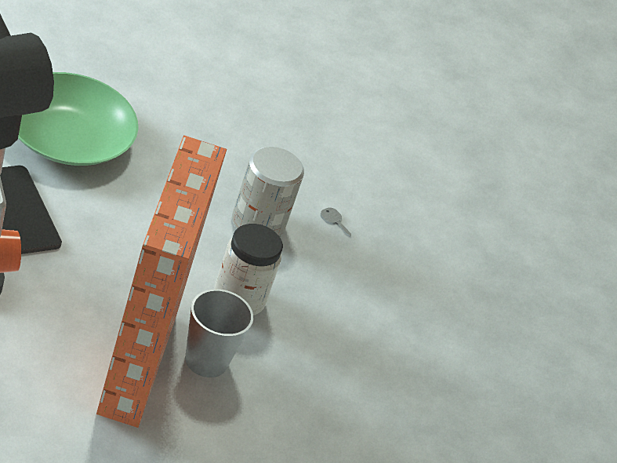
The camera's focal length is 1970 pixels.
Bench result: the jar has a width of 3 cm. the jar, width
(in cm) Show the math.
Real span = 3.0 cm, as given
No estimate is needed, so the answer is 3.0 cm.
